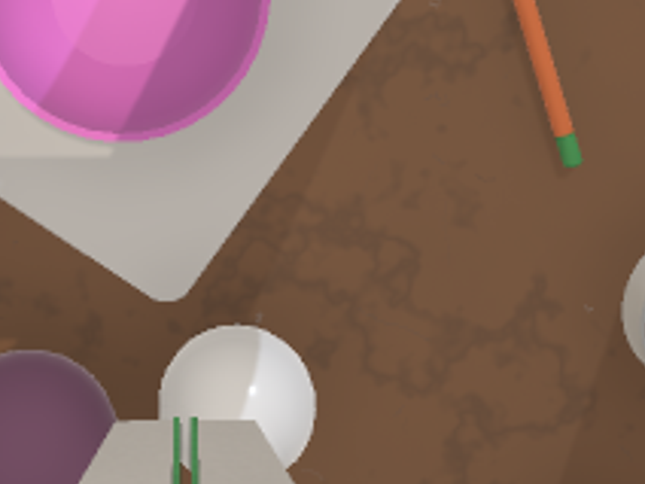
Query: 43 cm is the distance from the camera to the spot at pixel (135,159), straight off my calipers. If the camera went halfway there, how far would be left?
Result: 21.5 cm
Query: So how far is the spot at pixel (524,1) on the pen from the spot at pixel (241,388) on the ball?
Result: Approximately 20.7 cm
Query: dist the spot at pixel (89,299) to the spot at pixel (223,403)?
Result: Approximately 9.1 cm
